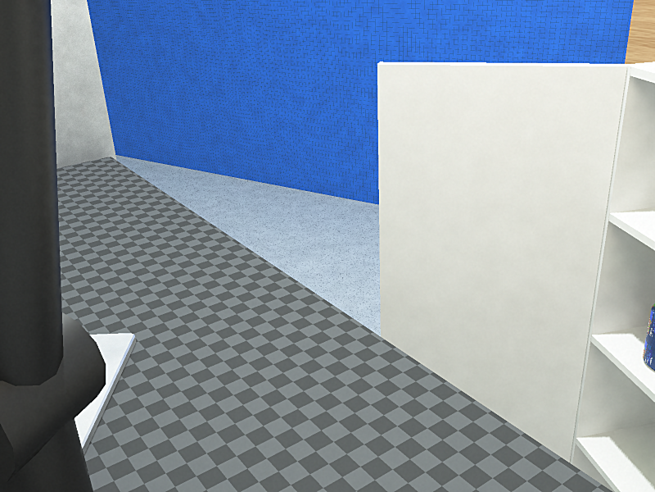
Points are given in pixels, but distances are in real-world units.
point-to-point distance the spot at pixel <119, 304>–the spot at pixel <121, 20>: 3.446 m
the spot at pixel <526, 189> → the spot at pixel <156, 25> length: 3.253 m
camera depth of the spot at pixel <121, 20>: 3.935 m
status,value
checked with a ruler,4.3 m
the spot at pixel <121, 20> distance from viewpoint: 4.3 m
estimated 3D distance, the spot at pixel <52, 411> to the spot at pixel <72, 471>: 0.071 m
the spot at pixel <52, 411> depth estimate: 0.466 m
